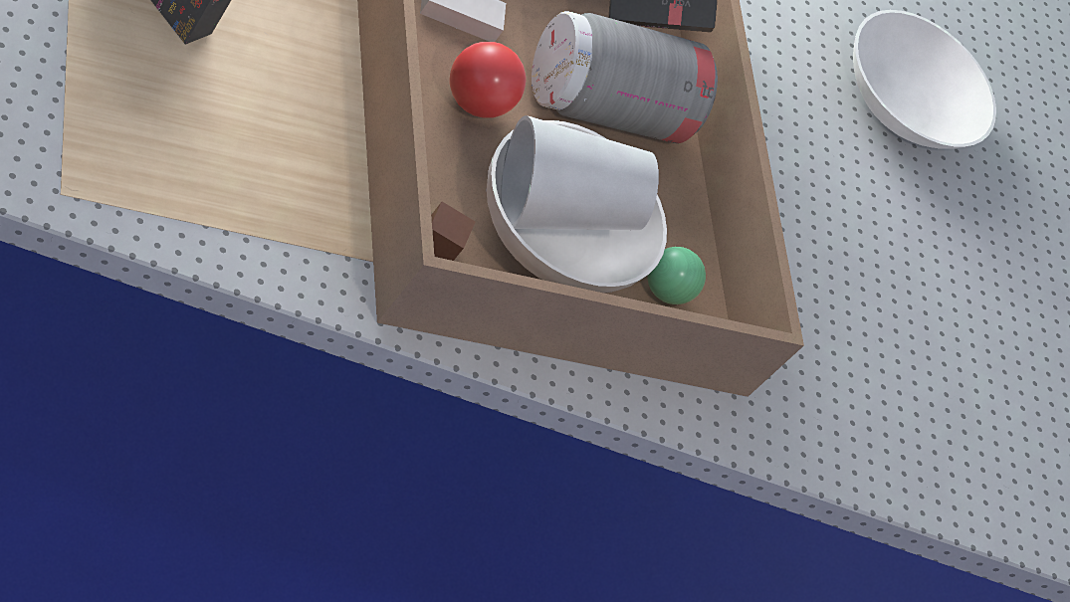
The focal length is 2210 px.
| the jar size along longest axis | 0.14 m. |
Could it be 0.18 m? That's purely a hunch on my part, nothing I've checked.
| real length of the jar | 0.14 m. |
